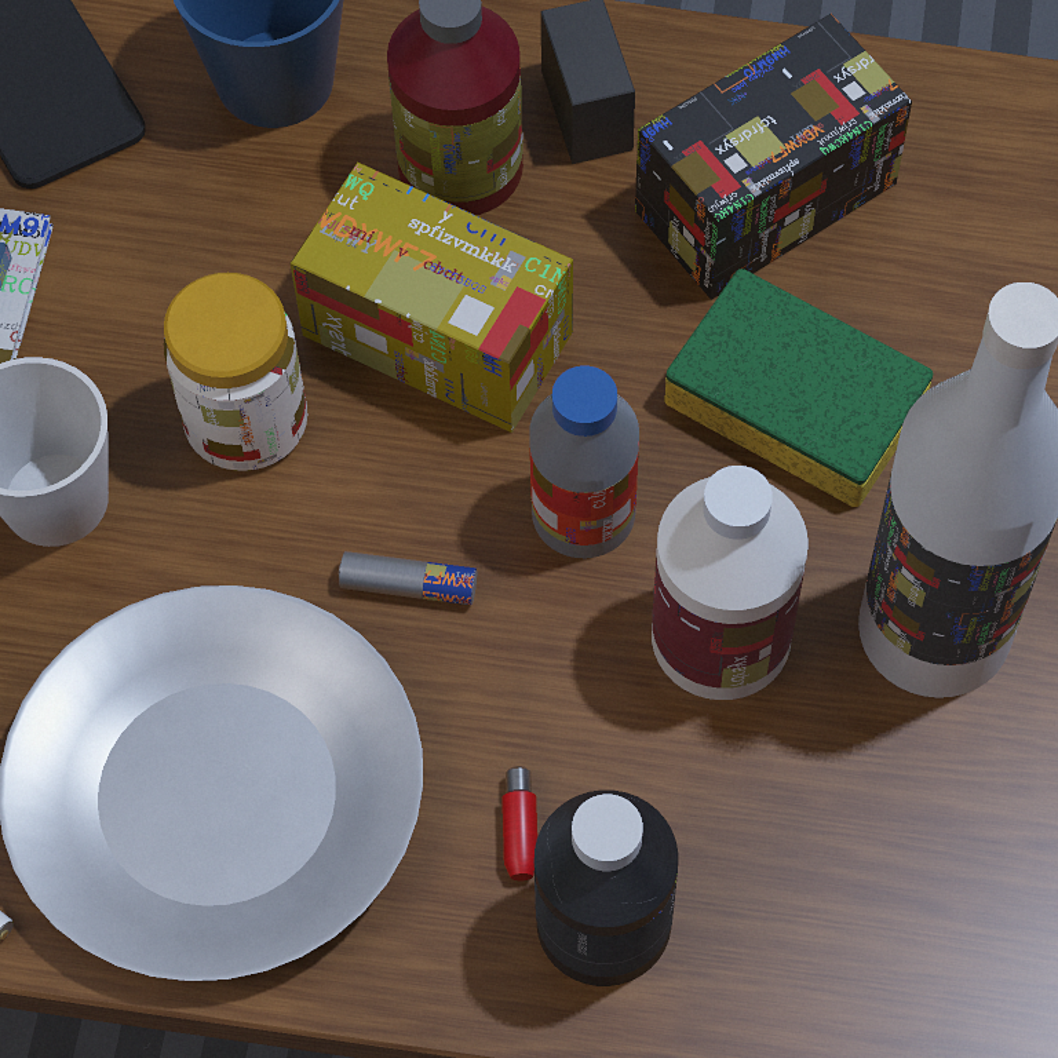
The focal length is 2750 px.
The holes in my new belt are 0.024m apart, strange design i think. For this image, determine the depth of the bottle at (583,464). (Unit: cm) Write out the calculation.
Real span ≈ 5.0 cm
Edge pixels: (531, 461), (637, 461)
Span in the image = 637 − 531 = 106 px
Depth = focal length × real span / span in the image = 2750 × 5.0 / 106 = 129.7 cm
